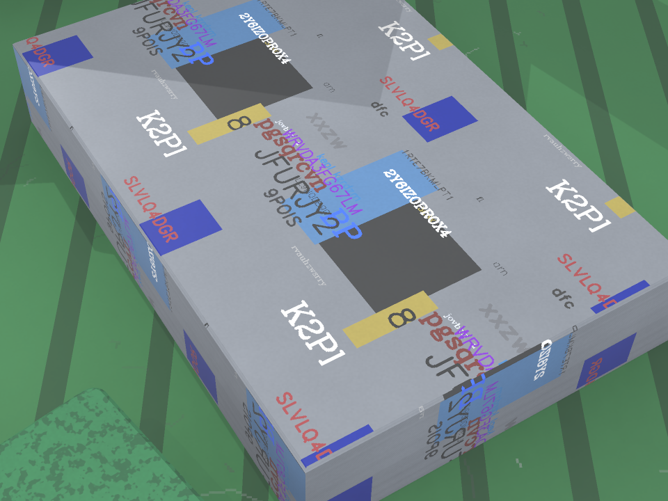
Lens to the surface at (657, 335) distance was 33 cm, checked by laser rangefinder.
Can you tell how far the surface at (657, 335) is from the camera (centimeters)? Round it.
33 cm

